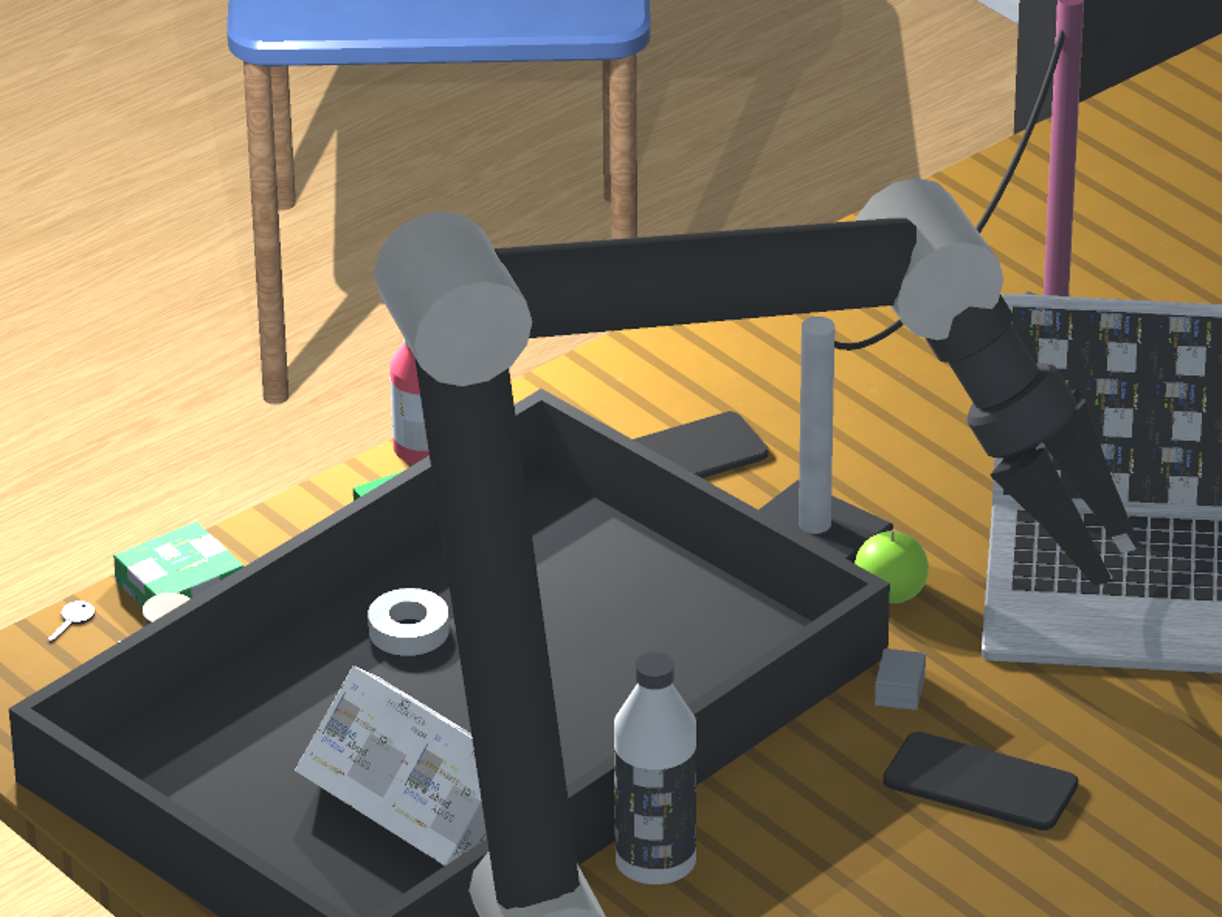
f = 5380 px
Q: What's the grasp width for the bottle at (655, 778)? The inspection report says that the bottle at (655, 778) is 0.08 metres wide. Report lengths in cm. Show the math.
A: Real size ≈ 8.0 cm (from the question)
There's nothing to calculate: the width is 8.0 cm.
